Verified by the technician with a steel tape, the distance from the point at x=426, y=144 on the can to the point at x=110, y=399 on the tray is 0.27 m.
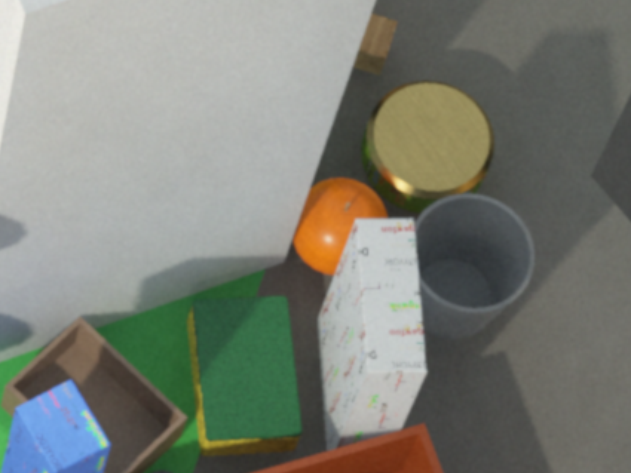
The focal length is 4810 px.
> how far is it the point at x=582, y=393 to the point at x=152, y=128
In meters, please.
Around 0.46 m.
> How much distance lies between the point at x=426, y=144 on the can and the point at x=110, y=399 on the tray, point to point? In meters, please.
0.27 m.
